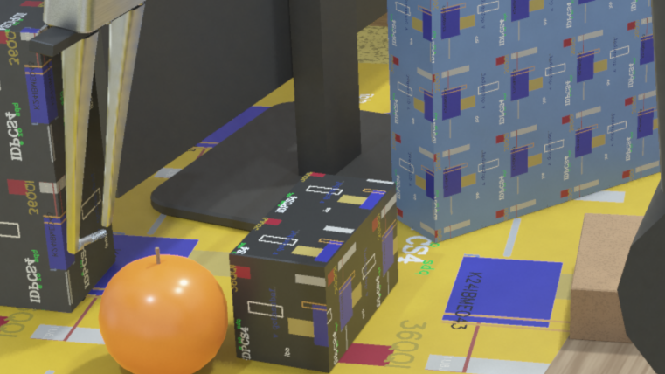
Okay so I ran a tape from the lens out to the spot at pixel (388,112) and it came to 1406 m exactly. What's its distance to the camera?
It looks closer to 1406 mm, so I'd double-check that 1406 m.
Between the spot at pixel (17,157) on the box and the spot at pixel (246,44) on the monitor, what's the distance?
193 mm.
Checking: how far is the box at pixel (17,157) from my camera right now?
1067 mm.
